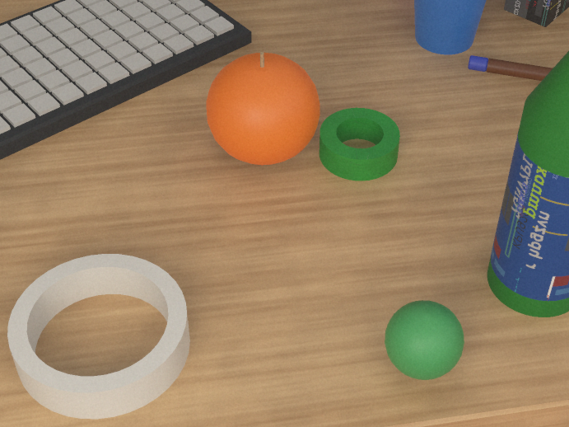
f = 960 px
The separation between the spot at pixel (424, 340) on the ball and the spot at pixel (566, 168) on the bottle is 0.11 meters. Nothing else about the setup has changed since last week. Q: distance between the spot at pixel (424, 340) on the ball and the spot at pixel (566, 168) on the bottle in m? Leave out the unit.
0.11

